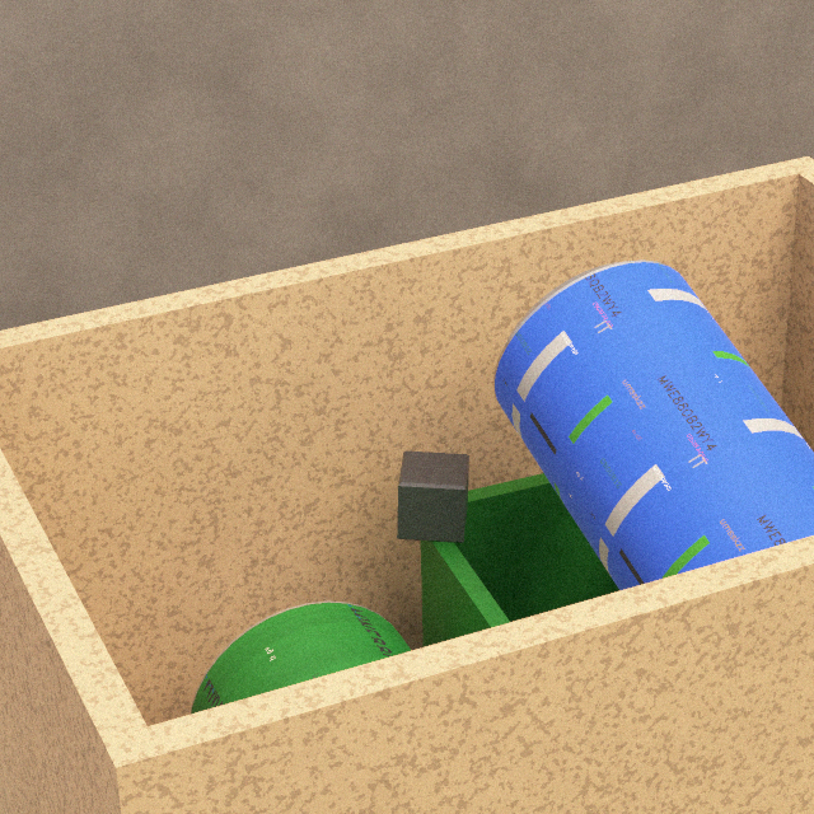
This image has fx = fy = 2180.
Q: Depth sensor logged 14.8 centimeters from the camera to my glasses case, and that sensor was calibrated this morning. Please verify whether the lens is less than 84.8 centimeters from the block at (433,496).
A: yes
